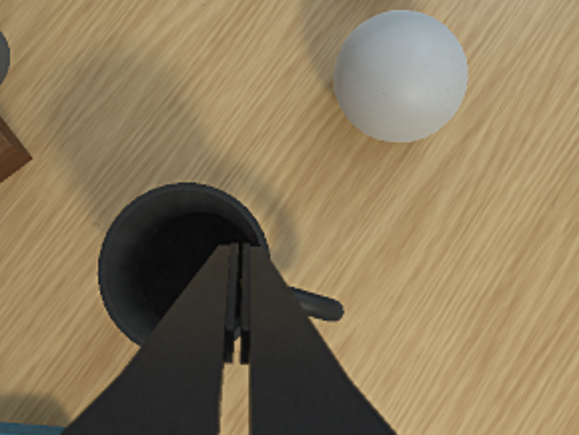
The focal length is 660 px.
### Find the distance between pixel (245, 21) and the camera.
Somewhere near 36.5 centimetres.

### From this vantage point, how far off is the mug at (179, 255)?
Somewhere near 34.6 centimetres.

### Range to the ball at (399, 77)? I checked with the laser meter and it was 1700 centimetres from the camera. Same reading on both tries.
That 1700 centimetres doesn't fit this picture. I'd estimate 30.1 centimetres.

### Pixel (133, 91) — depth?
Roughly 35.7 centimetres.

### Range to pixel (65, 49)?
The depth is 35.6 centimetres.

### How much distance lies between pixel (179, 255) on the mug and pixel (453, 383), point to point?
About 15.8 centimetres apart.

